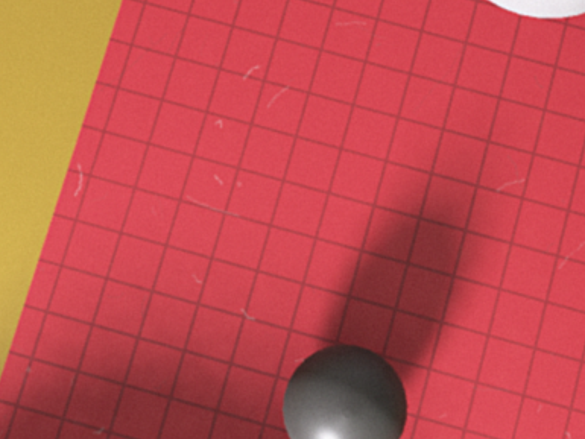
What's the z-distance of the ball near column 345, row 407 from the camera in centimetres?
23.5 centimeters.
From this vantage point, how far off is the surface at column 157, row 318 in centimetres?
About 28.4 centimeters.
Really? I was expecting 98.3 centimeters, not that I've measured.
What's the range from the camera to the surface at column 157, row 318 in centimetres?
28.4 centimeters or so.
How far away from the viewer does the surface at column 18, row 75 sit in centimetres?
It's roughly 30.1 centimeters from the lens.
